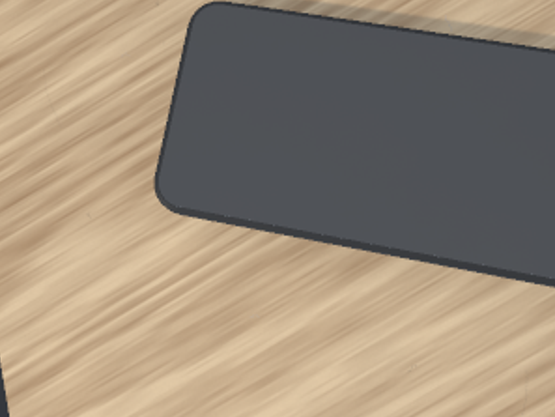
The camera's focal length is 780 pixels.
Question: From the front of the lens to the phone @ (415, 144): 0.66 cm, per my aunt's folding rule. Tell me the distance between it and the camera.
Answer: That 0.66 cm doesn't fit this picture. I'd estimate 24.8 cm.

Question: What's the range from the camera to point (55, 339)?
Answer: 25.6 cm

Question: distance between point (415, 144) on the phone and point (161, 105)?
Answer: 8.6 cm

